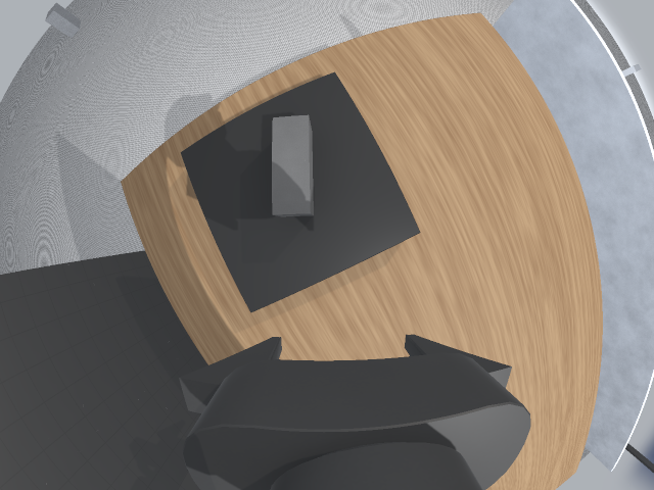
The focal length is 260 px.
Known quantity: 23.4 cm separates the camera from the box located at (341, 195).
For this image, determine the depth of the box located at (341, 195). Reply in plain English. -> The answer is 23.4 cm.
